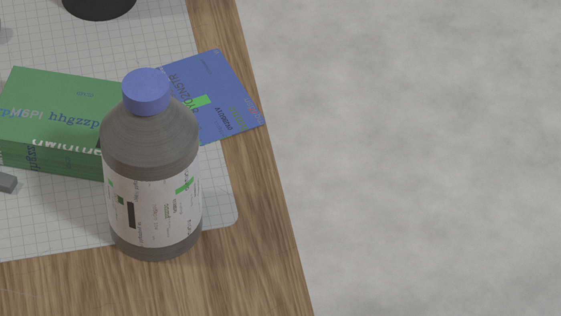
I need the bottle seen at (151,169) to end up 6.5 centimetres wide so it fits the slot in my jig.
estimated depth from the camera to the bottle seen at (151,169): 105.8 centimetres
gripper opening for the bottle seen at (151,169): 6.3 centimetres
